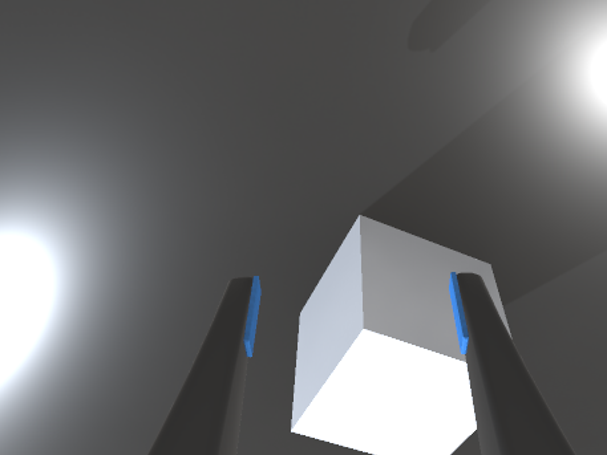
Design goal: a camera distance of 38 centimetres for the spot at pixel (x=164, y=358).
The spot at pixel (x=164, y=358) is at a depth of 19 centimetres.
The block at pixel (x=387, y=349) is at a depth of 13 centimetres.
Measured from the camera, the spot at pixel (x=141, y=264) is 17 centimetres away.
